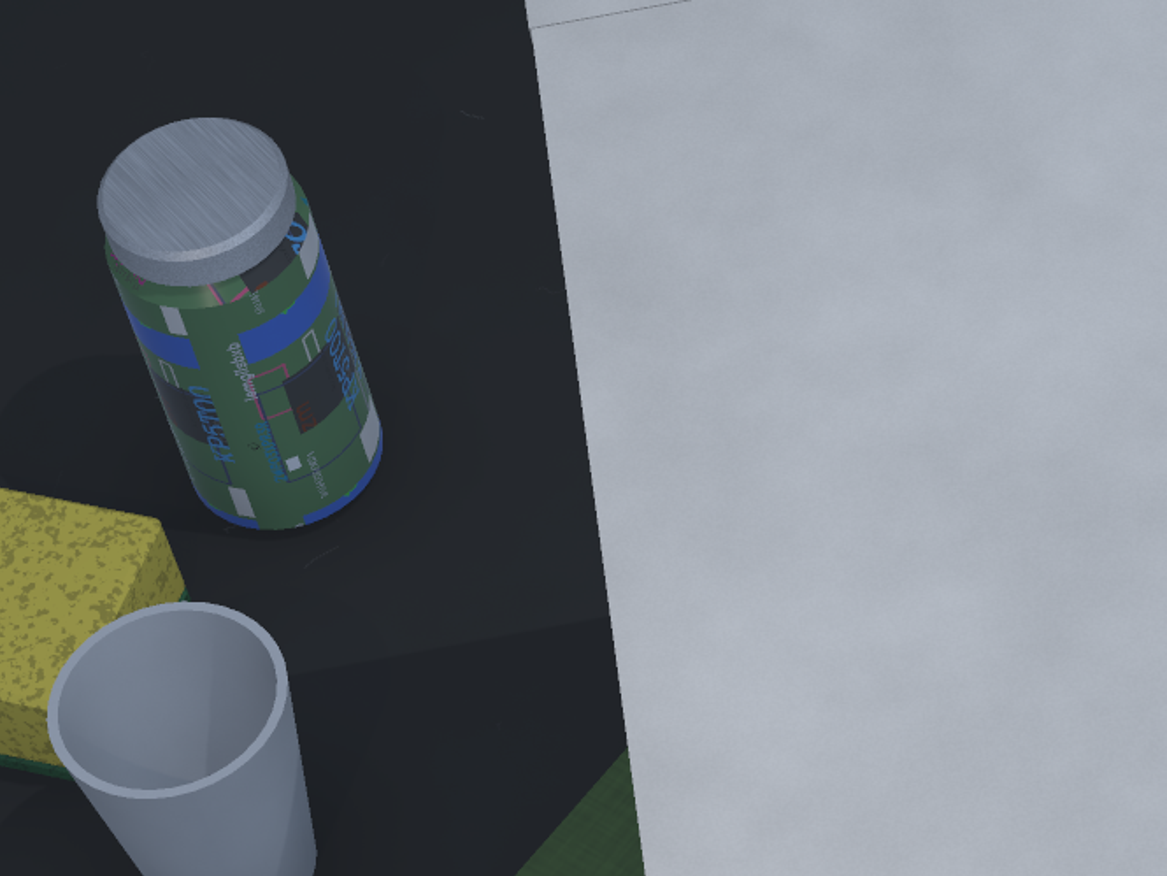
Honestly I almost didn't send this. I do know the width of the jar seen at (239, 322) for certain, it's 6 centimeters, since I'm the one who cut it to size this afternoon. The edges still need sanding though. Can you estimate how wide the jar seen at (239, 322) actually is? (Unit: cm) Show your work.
Real span = 6.0 cm (given)
There's nothing to calculate: the width is 6.0 cm.
